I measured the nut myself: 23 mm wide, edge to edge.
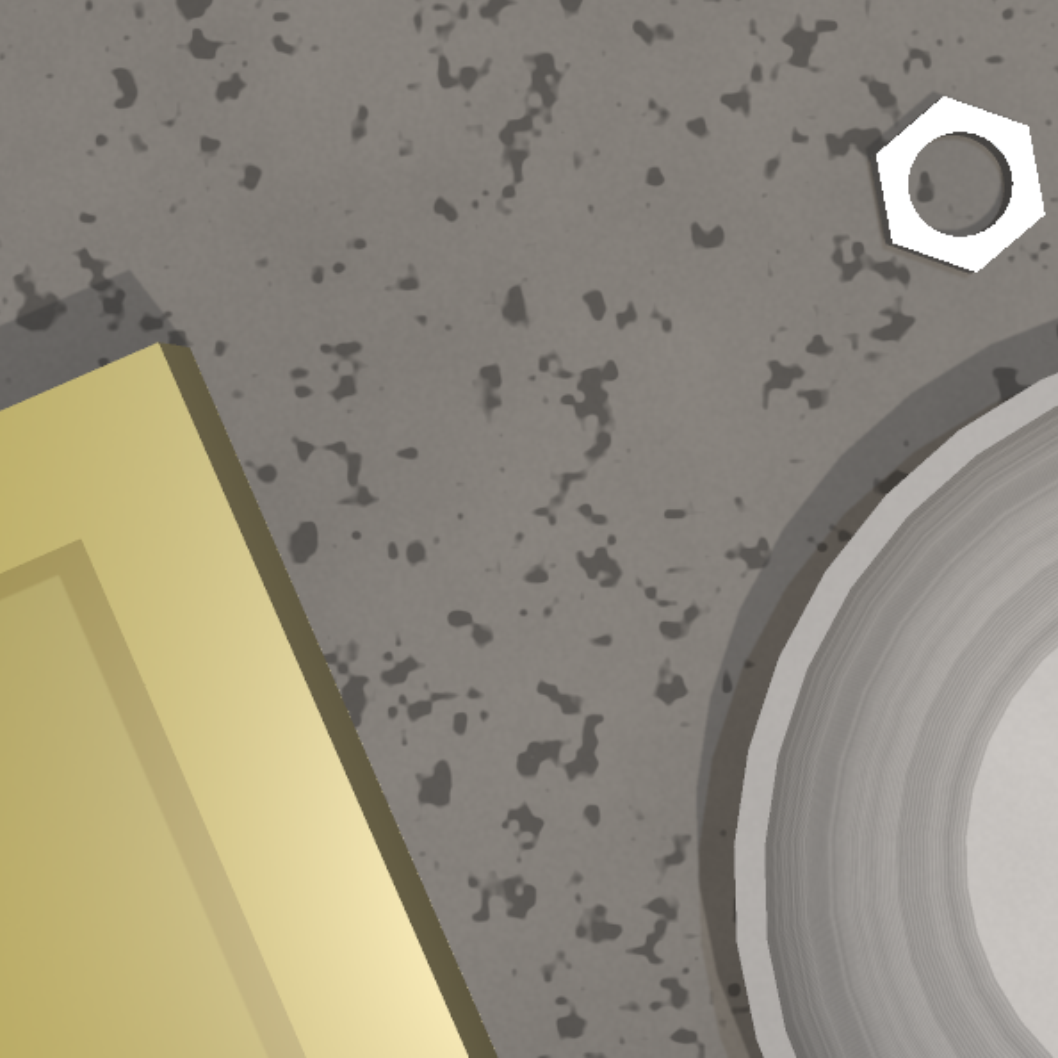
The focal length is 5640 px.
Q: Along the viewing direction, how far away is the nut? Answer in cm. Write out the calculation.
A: True span = 2.3 cm (given)
Endpoints: (888, 245), (1025, 127)
Span in pixels = sqrt((1025 - 888)^2 + (245 - 127)^2) = 181 px
Depth = focal length * true span / span in pixels = 5640 * 2.3 / 181 = 71.7 cm
